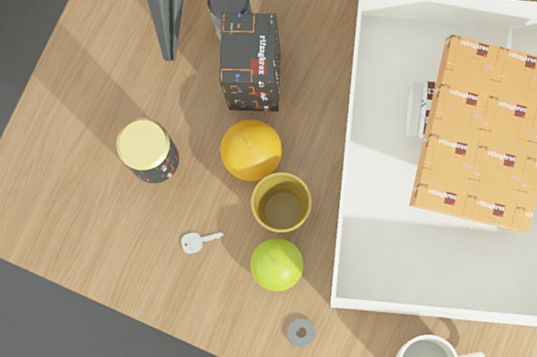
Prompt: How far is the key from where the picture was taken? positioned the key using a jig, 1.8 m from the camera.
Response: 1.8 m

